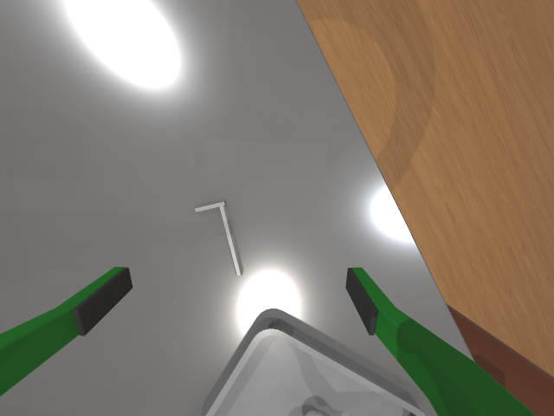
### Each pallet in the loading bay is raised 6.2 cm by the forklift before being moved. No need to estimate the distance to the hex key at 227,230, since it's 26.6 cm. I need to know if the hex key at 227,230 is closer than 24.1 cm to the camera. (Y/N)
N

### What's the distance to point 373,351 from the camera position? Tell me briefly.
Depth: 28.5 cm.

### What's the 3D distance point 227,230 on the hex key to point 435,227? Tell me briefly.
143.5 cm

